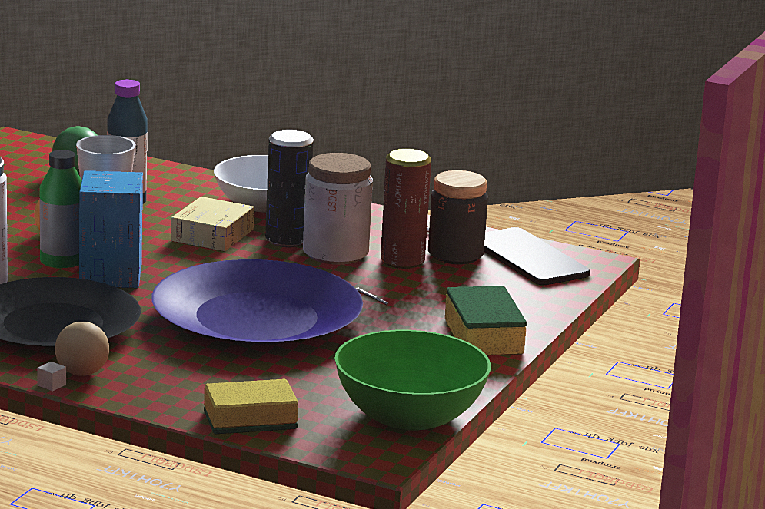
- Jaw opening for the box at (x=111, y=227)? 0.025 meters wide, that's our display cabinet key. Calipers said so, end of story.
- 0.07 meters
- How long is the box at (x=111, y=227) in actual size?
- 0.13 meters
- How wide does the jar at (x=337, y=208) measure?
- 0.08 meters
